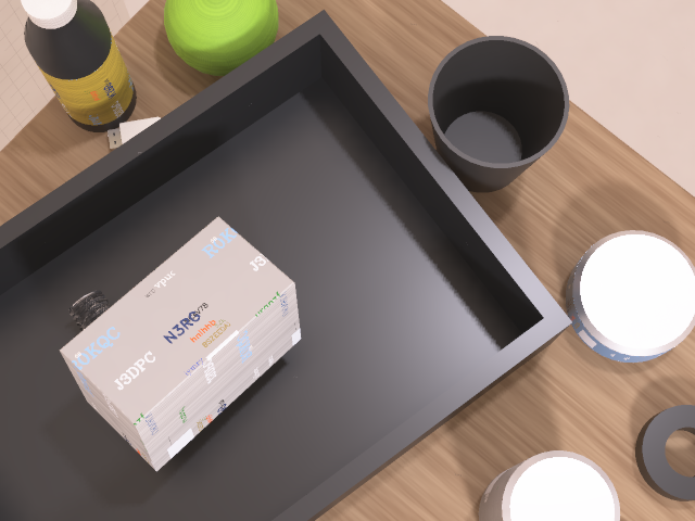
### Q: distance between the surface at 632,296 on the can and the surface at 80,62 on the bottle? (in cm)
38.2 cm

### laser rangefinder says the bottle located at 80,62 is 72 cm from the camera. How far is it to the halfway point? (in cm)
36 cm

